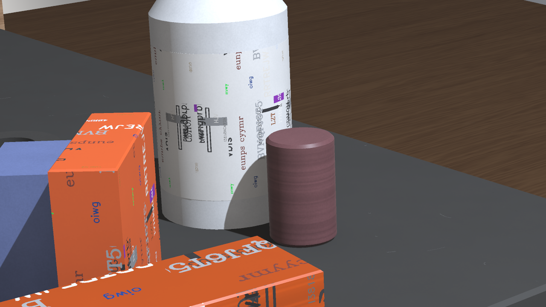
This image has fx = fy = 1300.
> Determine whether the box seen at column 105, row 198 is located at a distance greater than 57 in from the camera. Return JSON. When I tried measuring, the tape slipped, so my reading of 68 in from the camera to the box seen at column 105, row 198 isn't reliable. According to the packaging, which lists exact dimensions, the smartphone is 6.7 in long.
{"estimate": false}
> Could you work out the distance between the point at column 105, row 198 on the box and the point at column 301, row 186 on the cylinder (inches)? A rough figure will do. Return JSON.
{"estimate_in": 5}
